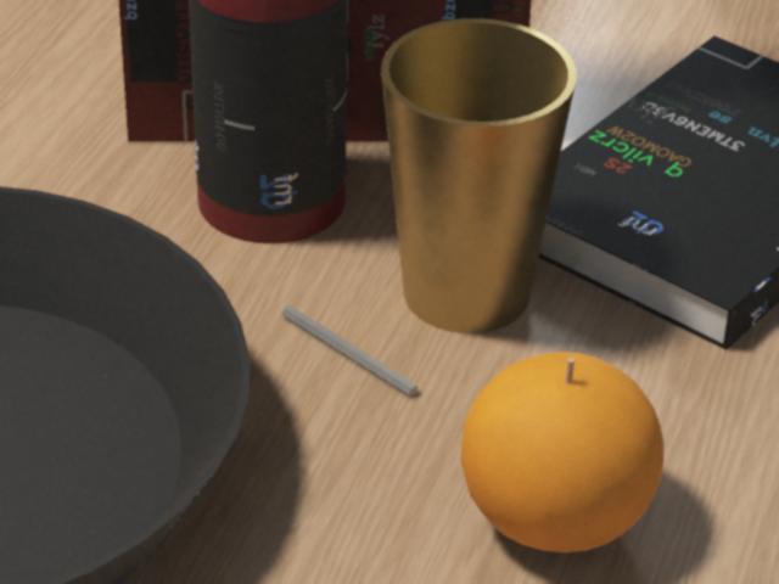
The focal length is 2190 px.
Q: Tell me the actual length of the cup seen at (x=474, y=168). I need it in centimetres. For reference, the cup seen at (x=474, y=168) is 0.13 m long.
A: 13 centimetres.
